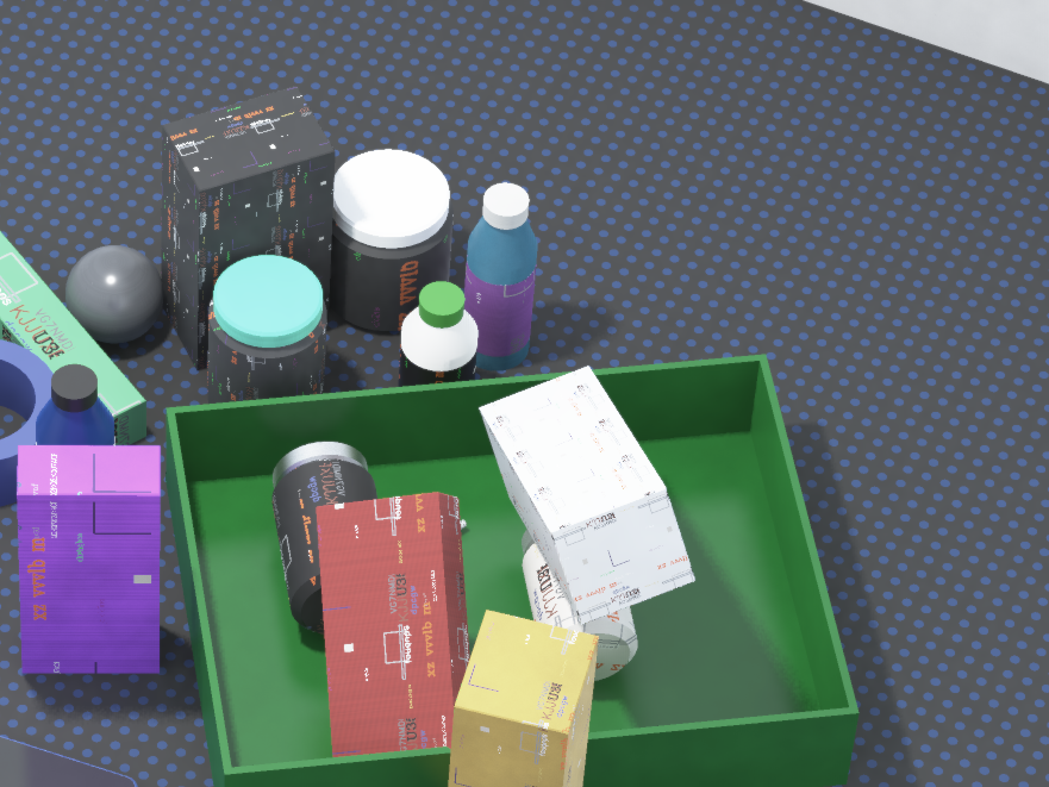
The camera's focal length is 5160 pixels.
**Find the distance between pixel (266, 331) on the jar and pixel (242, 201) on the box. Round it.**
9 centimeters

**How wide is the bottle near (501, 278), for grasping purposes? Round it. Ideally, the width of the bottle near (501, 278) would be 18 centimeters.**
5 centimeters

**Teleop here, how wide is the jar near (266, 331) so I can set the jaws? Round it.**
8 centimeters

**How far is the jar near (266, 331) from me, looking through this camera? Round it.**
337 centimeters

